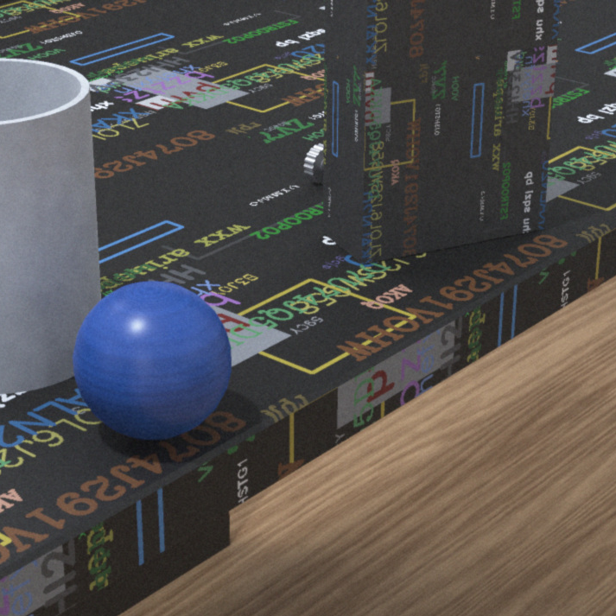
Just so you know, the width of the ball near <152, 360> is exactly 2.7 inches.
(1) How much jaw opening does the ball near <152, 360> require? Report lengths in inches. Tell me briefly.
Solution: 2.7 inches
